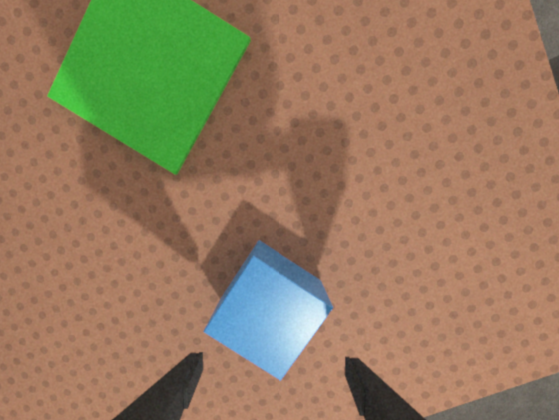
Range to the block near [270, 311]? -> 16cm
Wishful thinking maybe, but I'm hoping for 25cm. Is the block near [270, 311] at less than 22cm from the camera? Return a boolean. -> true
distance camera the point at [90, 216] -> 21cm
